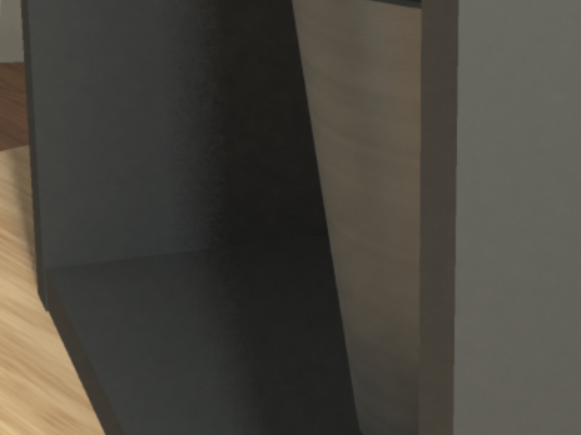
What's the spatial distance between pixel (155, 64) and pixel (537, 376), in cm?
around 24.1 centimetres
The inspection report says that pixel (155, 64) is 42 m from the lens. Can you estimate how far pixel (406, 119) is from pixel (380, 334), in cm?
around 4.1 centimetres
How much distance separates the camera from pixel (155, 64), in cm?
That 42 m doesn't fit this picture. I'd estimate 42.5 centimetres.
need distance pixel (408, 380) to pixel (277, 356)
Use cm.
around 5.5 centimetres
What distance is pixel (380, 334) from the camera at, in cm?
around 34.2 centimetres
